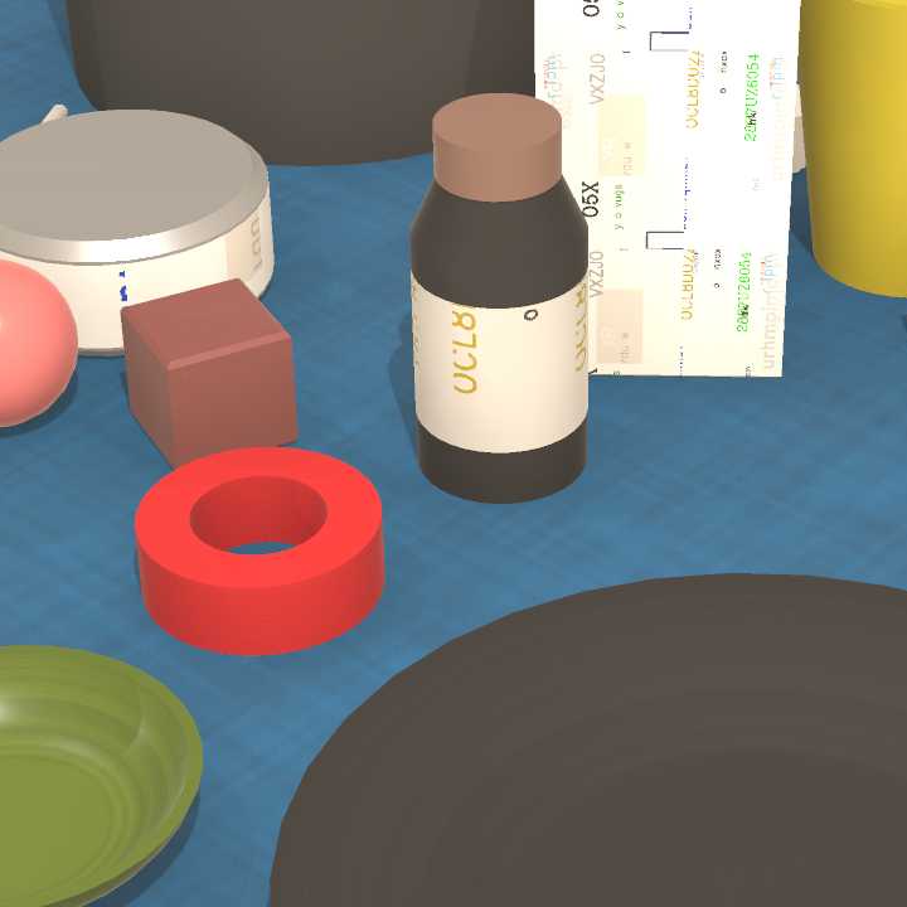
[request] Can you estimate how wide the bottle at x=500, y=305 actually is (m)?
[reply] 0.041
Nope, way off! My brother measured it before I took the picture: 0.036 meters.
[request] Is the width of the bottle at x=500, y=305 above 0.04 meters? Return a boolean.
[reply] False
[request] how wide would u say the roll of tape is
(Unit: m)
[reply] 0.048
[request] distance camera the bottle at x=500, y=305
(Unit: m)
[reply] 0.549
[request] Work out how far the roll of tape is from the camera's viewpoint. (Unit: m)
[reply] 0.525
